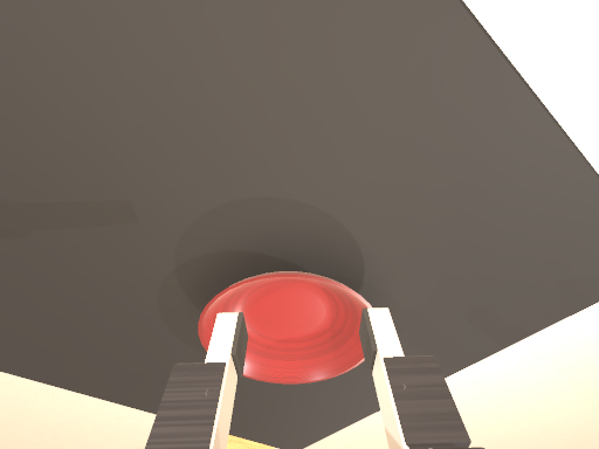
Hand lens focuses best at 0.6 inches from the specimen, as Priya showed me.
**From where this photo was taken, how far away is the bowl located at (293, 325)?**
approx. 11.7 inches

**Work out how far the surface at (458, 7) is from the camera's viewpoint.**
approx. 6 inches

